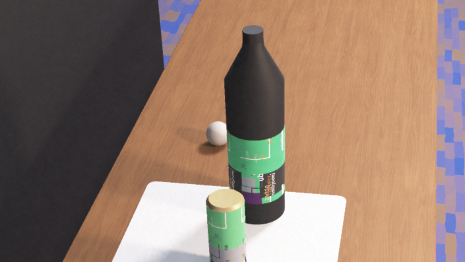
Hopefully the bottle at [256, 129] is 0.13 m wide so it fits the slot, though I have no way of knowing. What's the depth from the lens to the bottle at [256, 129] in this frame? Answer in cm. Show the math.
Physical span ~ 8.5 cm
Edge pixels: (226, 125), (284, 124)
Span in pixels = sqrt((284 - 226)**2 + (125 - 124)**2) = 58 px
Focal length ~ 900 px
Distance = focal length * physical span / span in pixels = 900 * 8.5 / 58 = 131.9 cm
